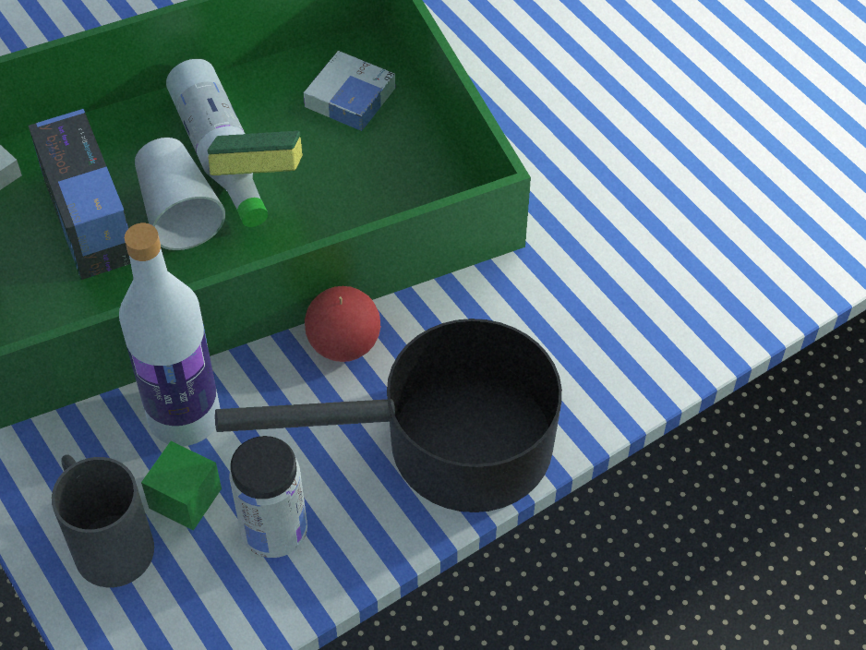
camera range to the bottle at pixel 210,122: 1.8 m
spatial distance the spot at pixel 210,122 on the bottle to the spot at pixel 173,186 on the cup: 0.12 m
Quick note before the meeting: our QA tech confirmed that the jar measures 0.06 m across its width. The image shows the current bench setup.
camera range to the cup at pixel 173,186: 1.64 m
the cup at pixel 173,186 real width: 0.07 m
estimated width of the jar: 0.06 m
